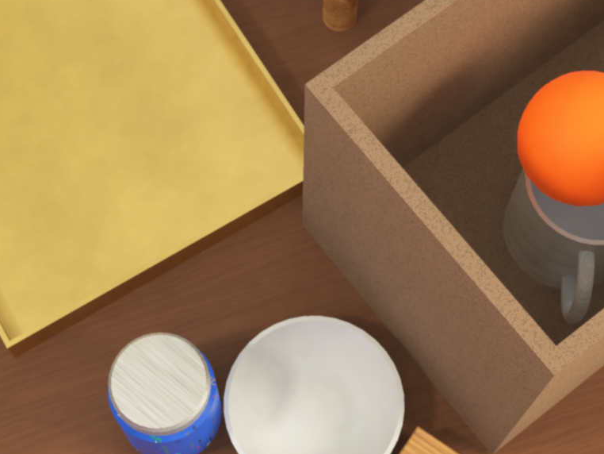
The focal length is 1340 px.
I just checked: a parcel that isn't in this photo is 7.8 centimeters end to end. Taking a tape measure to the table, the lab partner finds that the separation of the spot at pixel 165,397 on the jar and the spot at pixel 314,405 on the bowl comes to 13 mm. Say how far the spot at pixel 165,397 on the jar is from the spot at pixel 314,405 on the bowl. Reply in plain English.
It looks closer to 12.8 centimeters, so I'd double-check that 13 mm.

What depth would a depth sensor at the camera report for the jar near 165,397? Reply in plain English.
Depth: 78.4 centimeters.

